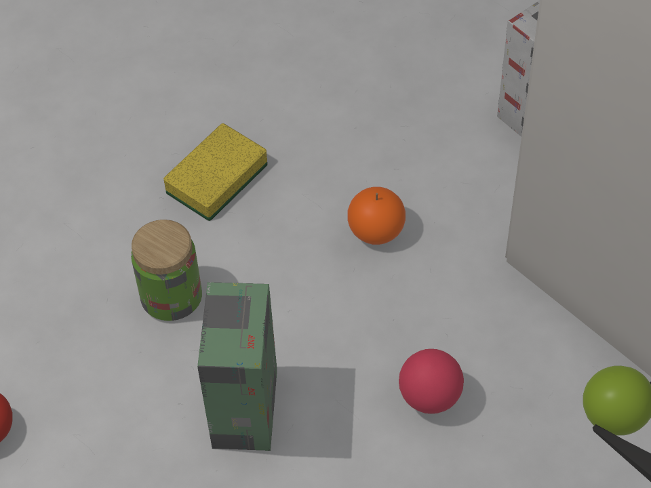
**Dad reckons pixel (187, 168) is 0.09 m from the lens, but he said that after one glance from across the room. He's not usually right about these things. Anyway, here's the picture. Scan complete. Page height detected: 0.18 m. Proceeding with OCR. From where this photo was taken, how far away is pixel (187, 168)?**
Looks like 1.7 m.

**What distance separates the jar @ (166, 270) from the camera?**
1.53 m from the camera.

